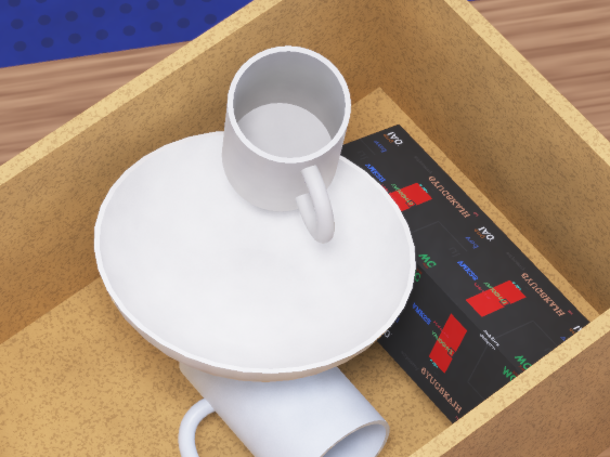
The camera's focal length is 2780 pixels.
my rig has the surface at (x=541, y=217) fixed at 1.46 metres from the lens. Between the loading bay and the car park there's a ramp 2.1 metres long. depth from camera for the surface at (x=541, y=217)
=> From what you told me, 1.46 metres.
